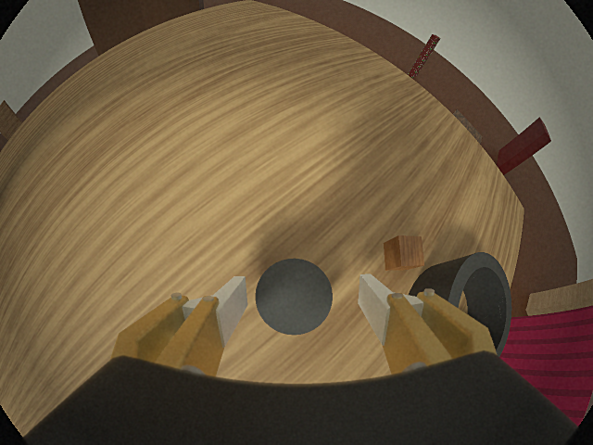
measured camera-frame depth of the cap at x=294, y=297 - 11.3 centimetres
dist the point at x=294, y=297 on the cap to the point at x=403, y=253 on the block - 8.3 centimetres
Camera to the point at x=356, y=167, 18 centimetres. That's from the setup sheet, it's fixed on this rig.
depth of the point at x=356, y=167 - 18 centimetres
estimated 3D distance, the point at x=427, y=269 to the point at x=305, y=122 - 17.1 centimetres
